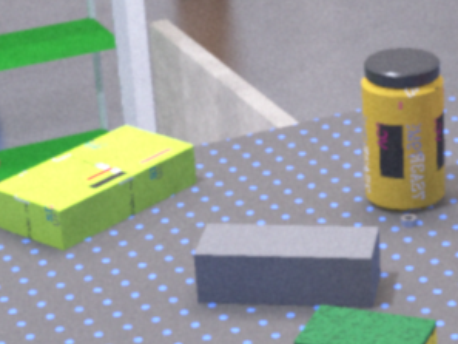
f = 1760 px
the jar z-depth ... 1.56 m
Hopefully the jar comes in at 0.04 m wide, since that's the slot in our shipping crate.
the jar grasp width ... 0.07 m
